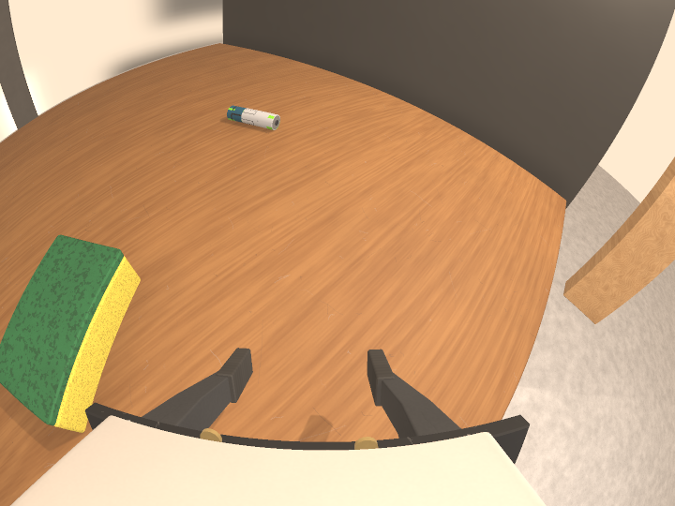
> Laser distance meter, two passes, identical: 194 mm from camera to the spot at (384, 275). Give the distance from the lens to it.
194 mm
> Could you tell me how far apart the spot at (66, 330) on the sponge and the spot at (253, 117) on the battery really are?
about 272 mm
